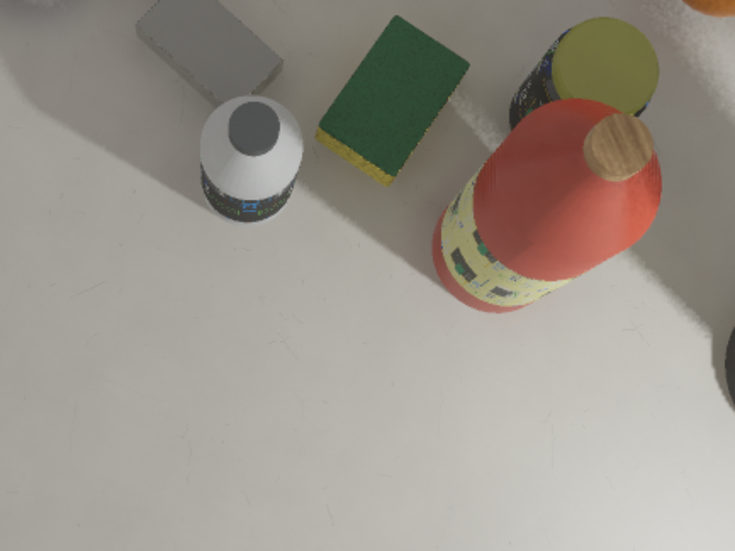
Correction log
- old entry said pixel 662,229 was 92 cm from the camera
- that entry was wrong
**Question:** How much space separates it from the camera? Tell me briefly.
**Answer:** Maybe 100.1 cm.

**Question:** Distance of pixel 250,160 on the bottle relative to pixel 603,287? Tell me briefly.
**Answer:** Just about 28.5 cm.

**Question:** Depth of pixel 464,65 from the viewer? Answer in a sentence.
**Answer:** It's about 96 cm away.

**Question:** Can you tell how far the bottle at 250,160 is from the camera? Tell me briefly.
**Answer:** 84.1 cm from the camera.

